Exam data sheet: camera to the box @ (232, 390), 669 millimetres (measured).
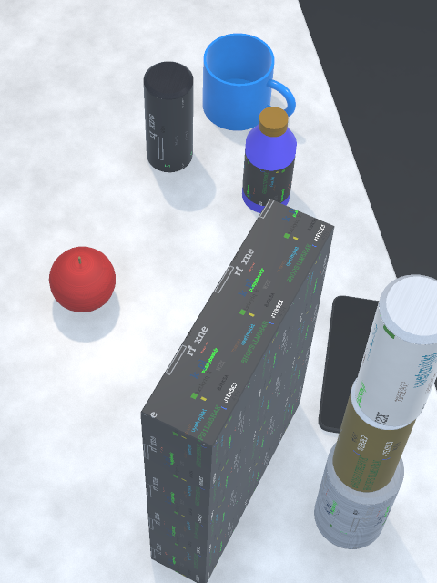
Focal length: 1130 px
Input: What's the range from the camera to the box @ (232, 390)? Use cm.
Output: 66.9 centimeters.
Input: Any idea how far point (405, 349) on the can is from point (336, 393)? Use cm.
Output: 33.5 centimeters.
